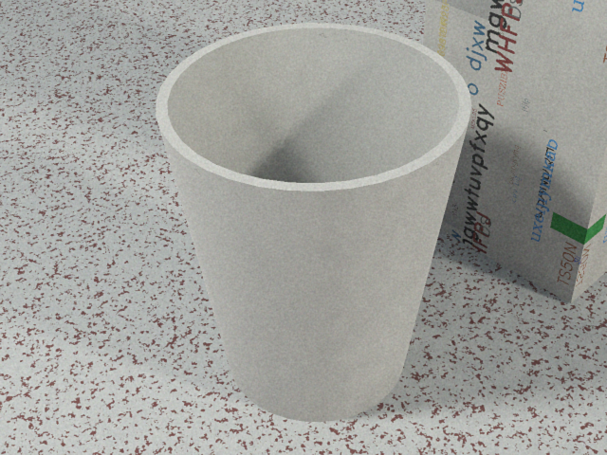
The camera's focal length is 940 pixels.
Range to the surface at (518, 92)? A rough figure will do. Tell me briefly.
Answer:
Maybe 29 cm.
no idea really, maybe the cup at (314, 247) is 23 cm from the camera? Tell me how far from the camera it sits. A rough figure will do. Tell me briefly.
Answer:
Looks like 22 cm.
